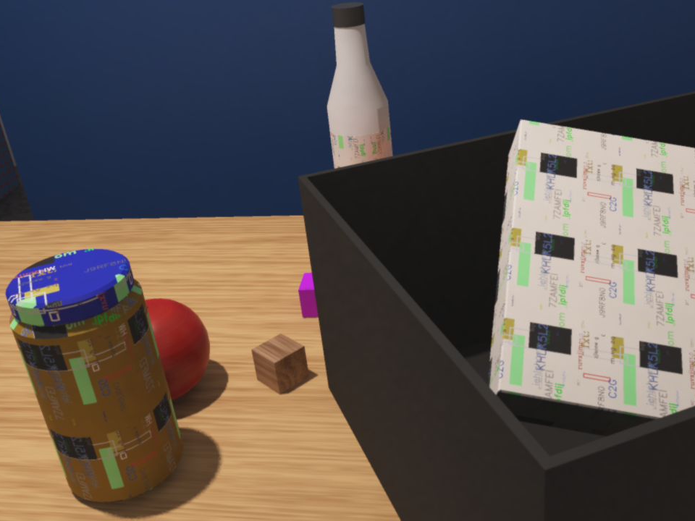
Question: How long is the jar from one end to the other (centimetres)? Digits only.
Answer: 15.8

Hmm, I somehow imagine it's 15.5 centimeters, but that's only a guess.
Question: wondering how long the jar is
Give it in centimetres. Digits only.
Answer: 15.8

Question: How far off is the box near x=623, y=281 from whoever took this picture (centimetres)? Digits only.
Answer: 38.1

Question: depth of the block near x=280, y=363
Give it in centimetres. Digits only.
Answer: 56.5

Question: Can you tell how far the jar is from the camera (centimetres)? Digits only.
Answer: 44

